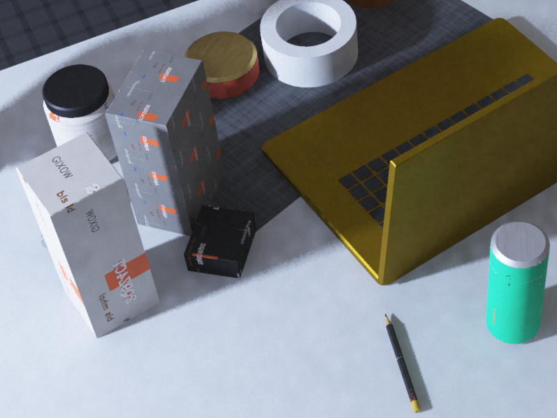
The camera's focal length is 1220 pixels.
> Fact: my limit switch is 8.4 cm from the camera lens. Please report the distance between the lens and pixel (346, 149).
133.3 cm.
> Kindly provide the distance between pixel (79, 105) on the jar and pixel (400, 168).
40.7 cm.
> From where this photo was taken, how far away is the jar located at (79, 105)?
129.5 cm.
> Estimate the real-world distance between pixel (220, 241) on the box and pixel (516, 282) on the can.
31.9 cm.
